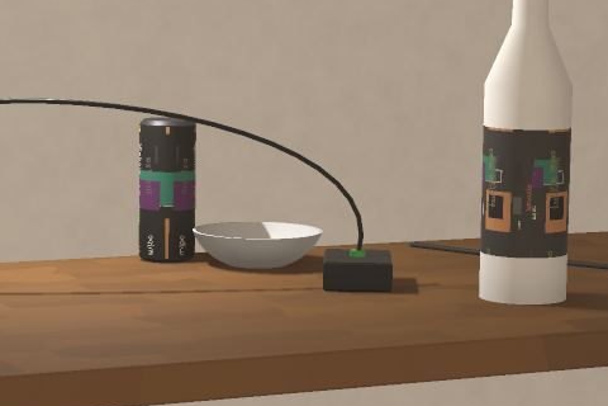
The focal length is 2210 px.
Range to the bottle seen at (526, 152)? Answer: about 1.88 m
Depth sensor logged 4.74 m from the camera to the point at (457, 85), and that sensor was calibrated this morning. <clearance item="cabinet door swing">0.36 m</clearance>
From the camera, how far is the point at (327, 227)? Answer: about 4.64 m
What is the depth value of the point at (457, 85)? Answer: 4.74 m
